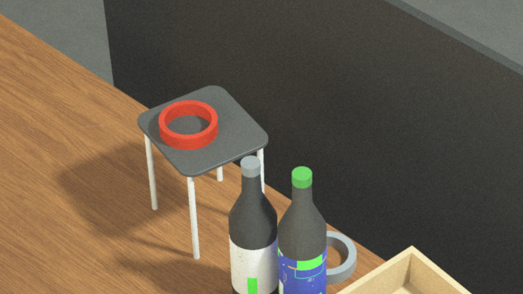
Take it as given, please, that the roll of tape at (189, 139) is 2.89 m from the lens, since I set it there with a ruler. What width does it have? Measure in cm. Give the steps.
Distance ≈ 289.0 cm (your figure)
Edge pixels: (159, 125), (217, 125)
Apparent span = 217 − 159 = 58 px
Focal length ≈ 1470 px
Physical span = distance × apparent span / focal length = 289.0 × 58 / 1470 = 11.4 cm
